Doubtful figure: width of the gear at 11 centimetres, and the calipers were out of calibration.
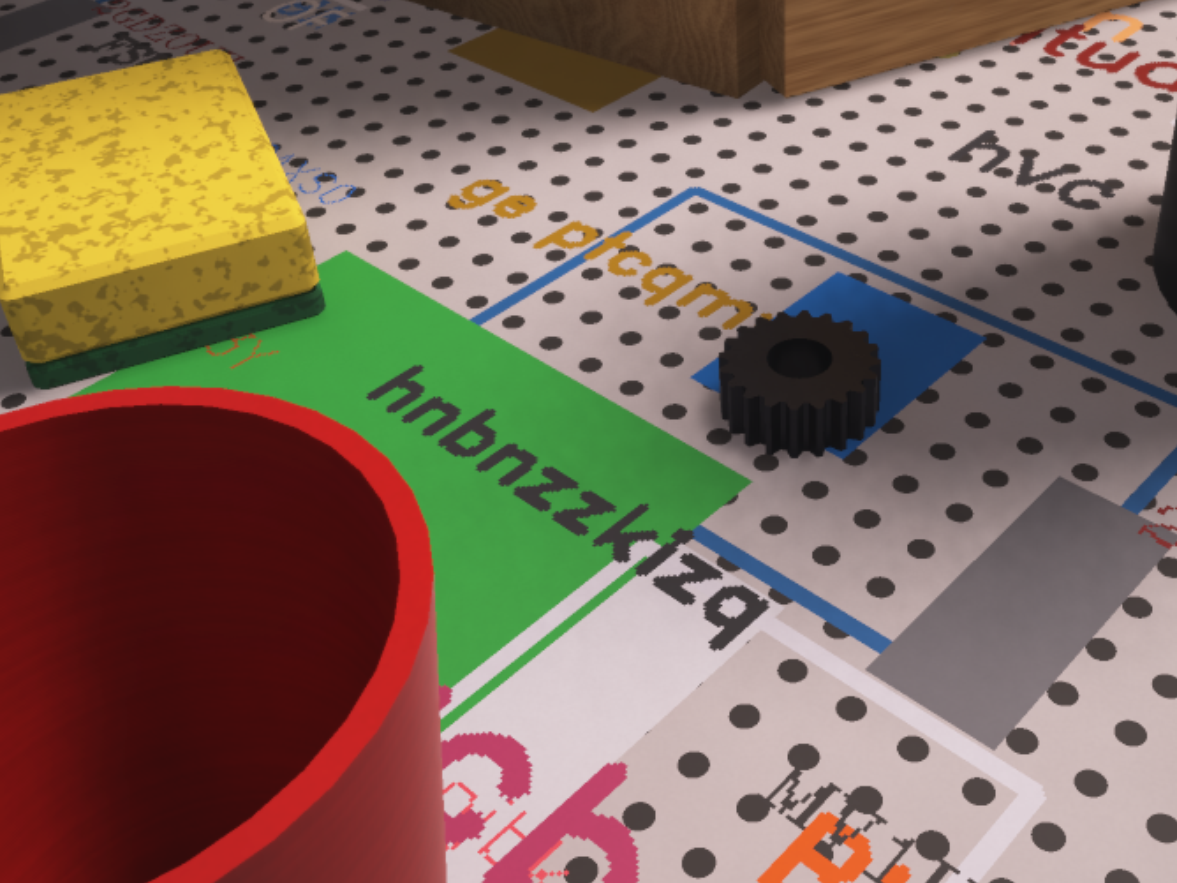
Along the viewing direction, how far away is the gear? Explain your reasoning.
Physical span: about 3.0 cm
Endpoints: (719, 384), (880, 384)
Span in pixels = 880 - 719 = 161 px
Focal length: about 1470 px
Depth = focal length * physical span / span in pixels = 1470 * 3.0 / 161 = 27.4 cm
